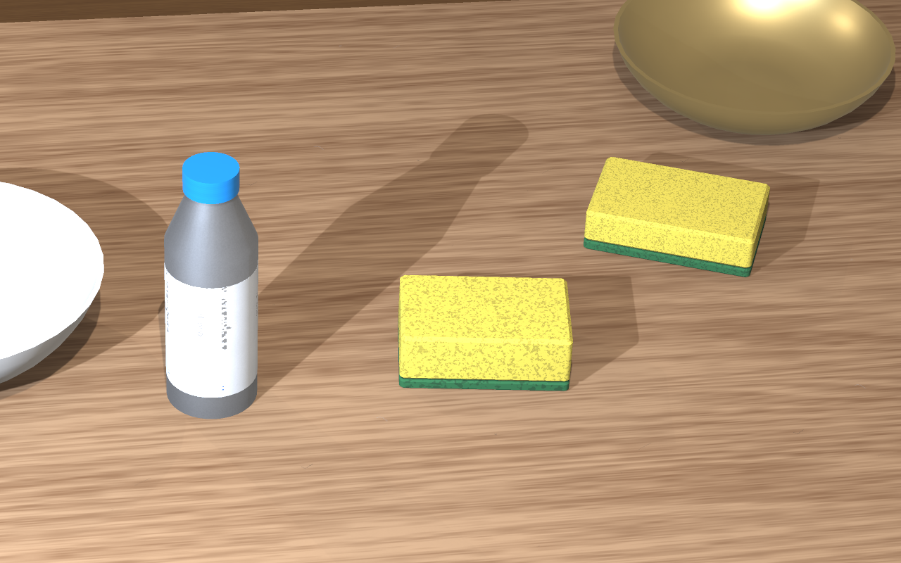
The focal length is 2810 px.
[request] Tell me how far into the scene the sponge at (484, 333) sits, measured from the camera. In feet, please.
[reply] Approx. 5.1 ft.
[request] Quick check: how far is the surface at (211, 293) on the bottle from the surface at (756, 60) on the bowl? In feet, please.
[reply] Approx. 1.7 ft.
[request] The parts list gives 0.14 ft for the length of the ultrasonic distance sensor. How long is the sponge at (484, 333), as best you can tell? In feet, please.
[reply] Approx. 0.3 ft.
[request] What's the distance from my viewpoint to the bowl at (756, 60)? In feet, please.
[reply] Approx. 6.1 ft.
